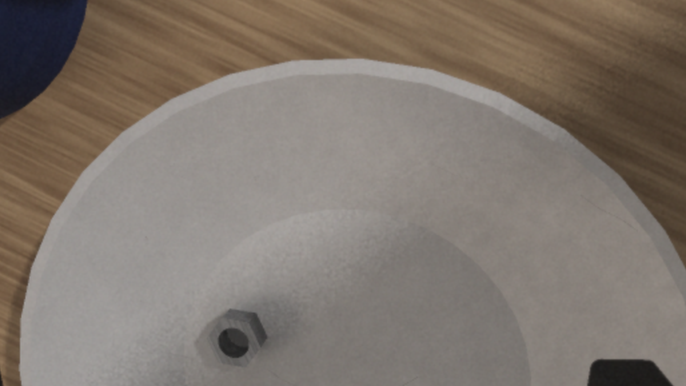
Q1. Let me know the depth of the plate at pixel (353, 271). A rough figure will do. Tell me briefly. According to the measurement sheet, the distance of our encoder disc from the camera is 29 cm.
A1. I'd estimate 15 cm.

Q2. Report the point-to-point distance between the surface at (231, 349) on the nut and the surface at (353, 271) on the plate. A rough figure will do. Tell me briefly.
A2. Around 4 cm, point to point.

